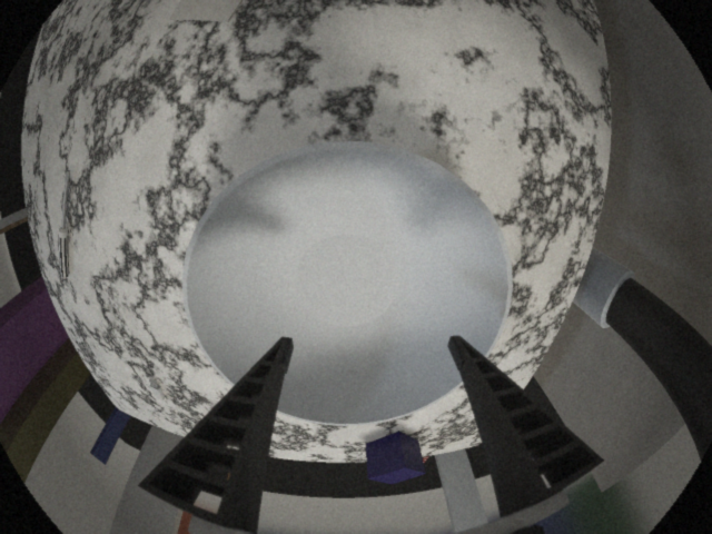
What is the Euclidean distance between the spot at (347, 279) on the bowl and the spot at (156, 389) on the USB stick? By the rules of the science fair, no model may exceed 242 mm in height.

Roughly 316 mm.

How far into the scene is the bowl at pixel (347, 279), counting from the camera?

Depth: 174 mm.

